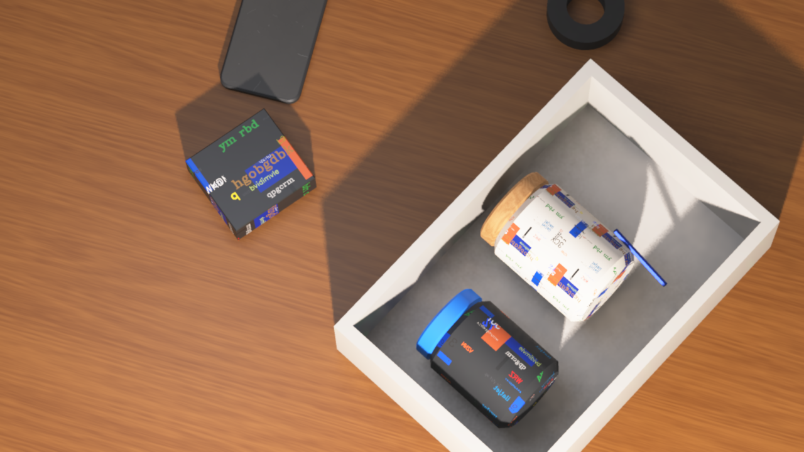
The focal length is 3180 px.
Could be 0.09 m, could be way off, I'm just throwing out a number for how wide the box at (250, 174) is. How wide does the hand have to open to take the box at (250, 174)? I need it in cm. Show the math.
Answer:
Distance from the camera ≈ 257.0 cm
Opposite edges: (210, 201), (291, 146)
Size in the image = √((291 − 210)² + (201 − 146)²) = 98 px
Real size = distance from the camera × size in the image / focal length = 257.0 × 98 / 3180 = 7.9 cm
